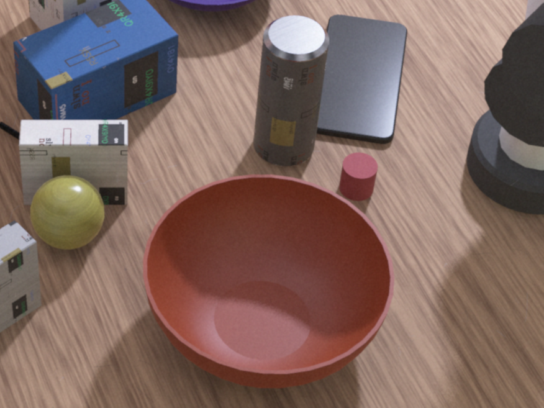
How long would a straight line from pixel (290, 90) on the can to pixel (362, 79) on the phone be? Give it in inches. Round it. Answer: Somewhere around 6 in.
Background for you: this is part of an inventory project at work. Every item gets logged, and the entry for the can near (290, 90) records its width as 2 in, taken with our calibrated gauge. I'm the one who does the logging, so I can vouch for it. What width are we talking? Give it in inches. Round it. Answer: 2 in wide.
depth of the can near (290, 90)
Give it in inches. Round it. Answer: The camera is 45 in from the can near (290, 90).
